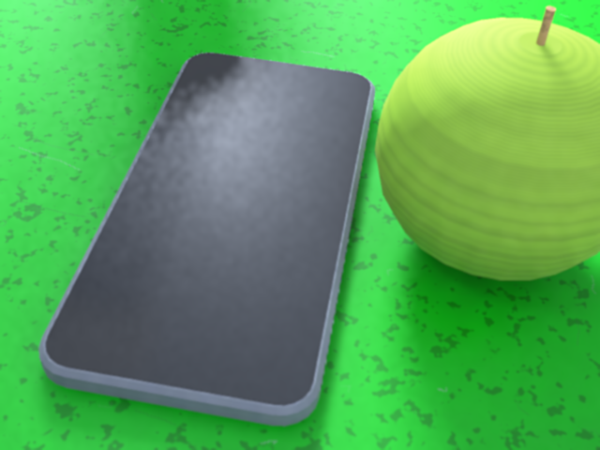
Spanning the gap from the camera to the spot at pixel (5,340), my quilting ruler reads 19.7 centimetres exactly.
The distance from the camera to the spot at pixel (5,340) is 19.7 centimetres.
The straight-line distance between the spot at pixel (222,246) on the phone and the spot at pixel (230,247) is 0.2 centimetres.
